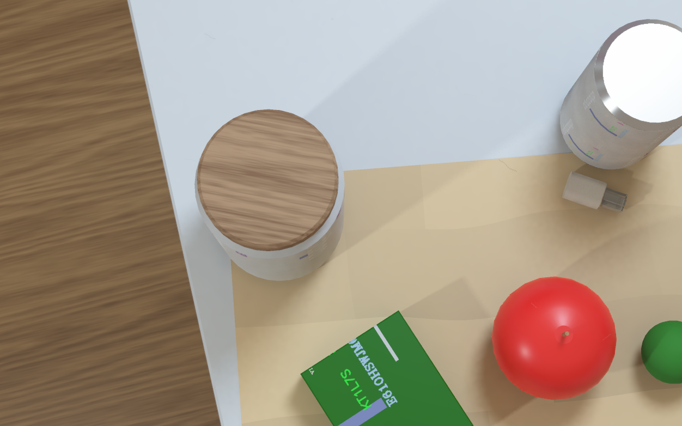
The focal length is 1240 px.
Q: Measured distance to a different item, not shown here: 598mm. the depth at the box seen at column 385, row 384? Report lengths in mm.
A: About 768mm
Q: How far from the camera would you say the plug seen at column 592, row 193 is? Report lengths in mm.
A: About 804mm
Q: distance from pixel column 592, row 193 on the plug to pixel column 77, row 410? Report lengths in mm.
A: About 935mm
